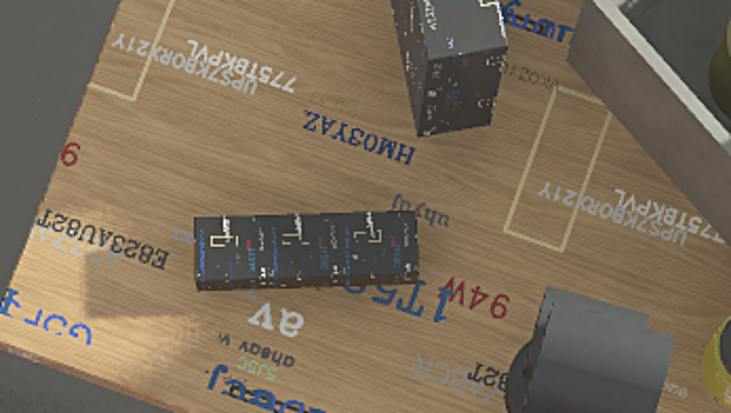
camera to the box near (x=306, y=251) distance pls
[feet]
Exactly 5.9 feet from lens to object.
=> 5.9 feet.
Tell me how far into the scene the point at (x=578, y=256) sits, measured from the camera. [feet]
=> 6 feet.
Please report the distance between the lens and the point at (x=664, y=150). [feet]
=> 5.9 feet.
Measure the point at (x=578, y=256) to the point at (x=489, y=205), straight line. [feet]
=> 0.2 feet.
